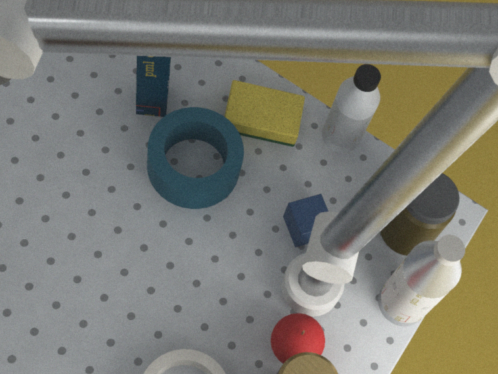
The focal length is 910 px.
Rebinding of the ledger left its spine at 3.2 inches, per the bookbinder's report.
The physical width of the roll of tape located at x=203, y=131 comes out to 4.4 inches.
